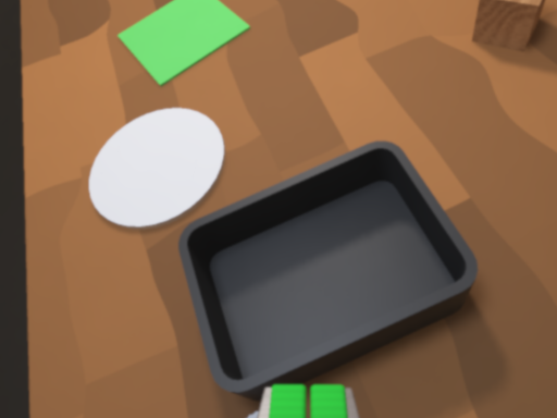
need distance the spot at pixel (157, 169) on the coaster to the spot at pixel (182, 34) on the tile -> approximately 13.7 centimeters
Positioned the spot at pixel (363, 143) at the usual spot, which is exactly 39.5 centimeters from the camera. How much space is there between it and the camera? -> 39.5 centimeters
